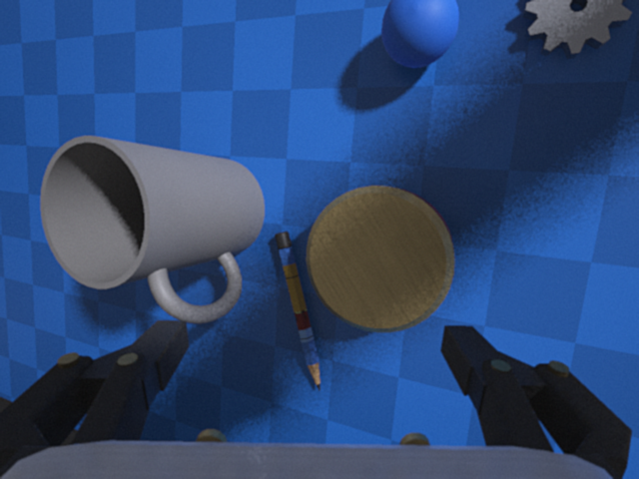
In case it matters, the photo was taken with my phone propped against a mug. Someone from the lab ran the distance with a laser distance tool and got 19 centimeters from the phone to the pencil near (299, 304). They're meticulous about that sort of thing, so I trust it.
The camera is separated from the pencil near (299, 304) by 19 centimeters.
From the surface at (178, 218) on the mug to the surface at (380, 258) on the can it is 9 centimeters.
